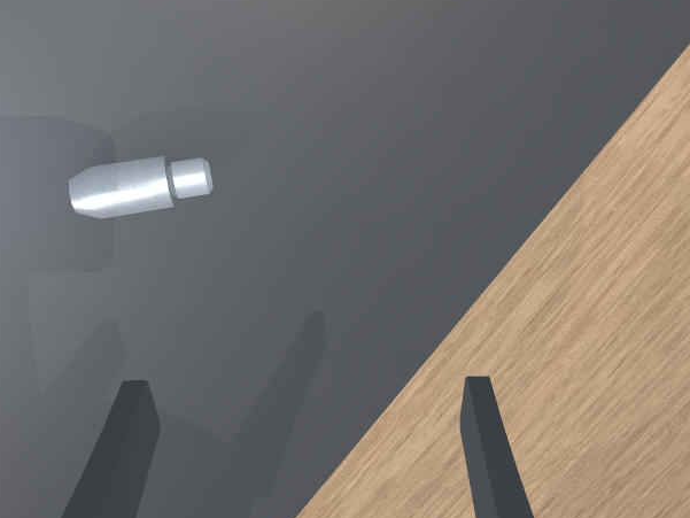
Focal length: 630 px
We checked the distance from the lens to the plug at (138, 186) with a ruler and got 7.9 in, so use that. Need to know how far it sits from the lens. 7.9 in.
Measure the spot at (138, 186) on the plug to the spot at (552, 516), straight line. 64.8 in.
